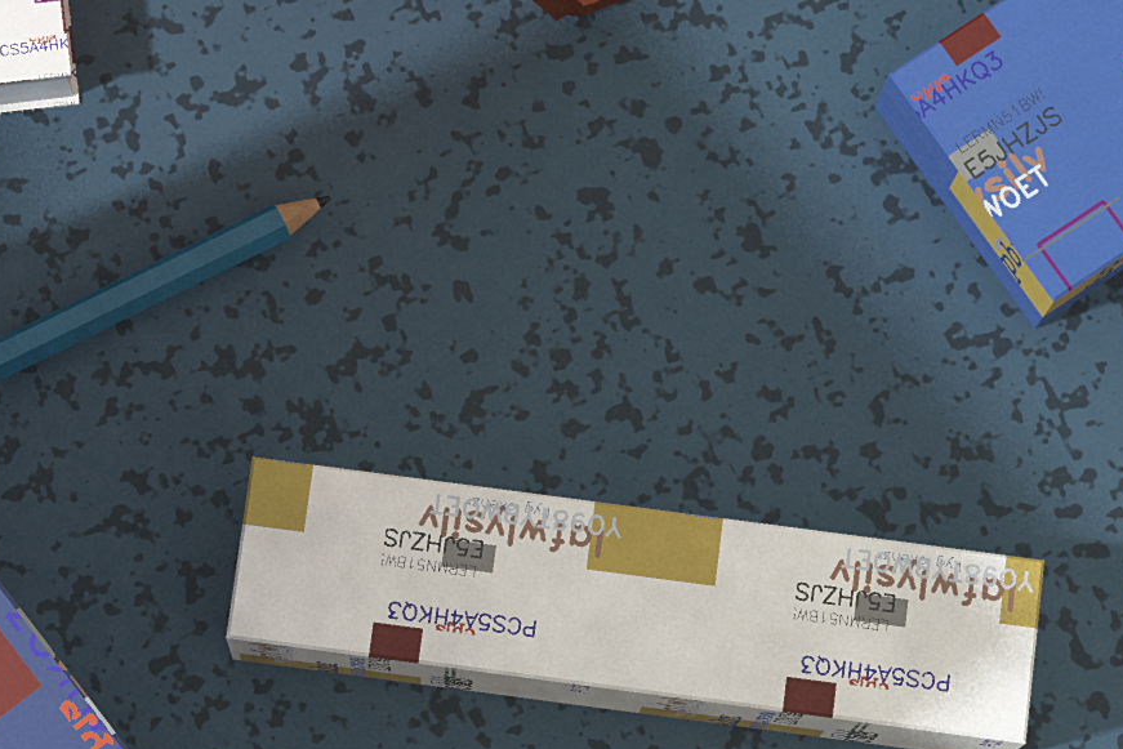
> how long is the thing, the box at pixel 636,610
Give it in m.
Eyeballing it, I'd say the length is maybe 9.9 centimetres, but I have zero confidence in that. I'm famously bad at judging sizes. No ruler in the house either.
0.192 m.
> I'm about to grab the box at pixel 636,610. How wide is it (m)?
0.05 m.
